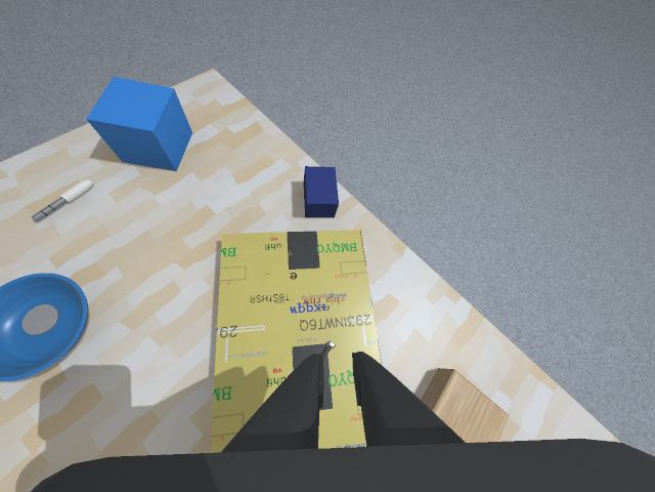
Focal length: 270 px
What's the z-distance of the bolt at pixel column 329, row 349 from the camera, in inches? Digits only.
8.9
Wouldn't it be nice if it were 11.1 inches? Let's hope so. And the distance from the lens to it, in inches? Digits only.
8.9
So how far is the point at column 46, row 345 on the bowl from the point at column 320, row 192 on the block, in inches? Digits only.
10.4
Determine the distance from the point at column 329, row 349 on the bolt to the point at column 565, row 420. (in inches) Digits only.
9.4
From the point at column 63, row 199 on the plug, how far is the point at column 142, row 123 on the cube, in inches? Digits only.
4.3
